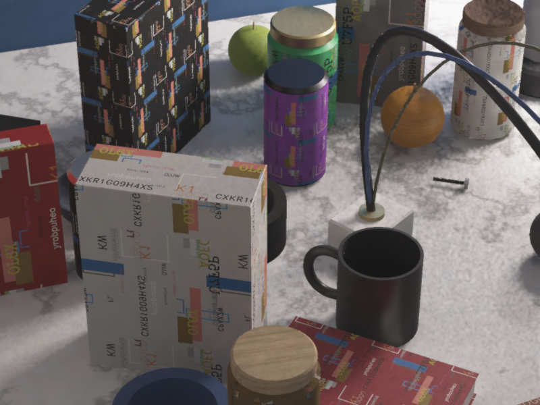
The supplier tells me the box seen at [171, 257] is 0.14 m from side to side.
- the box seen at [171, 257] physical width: 0.14 m
